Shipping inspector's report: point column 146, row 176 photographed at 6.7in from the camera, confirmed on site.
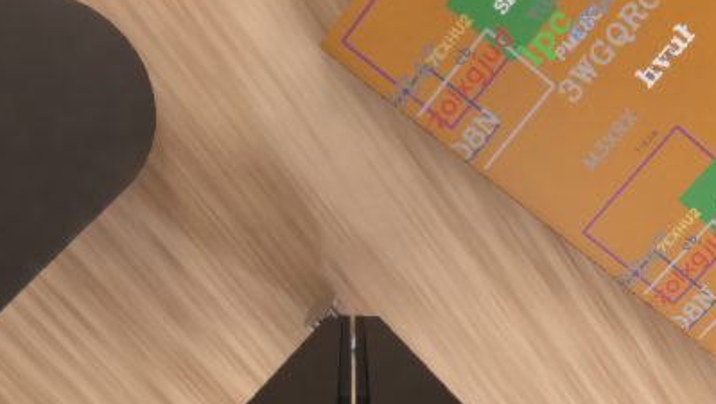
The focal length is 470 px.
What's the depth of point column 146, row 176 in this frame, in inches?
6.7in.
